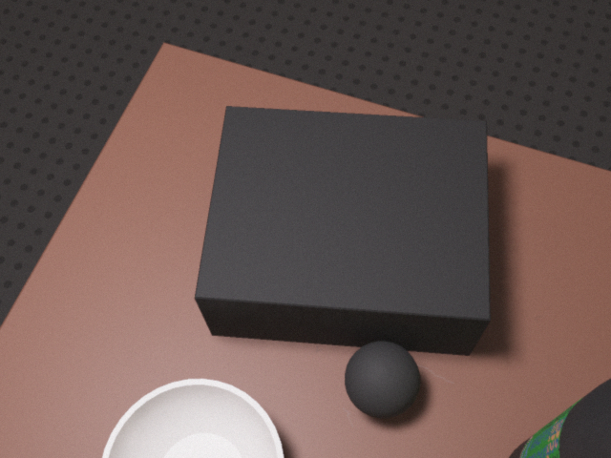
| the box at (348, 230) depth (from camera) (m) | 0.41 |
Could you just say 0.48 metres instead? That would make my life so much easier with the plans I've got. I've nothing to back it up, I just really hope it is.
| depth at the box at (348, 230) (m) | 0.41 |
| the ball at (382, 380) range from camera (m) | 0.4 |
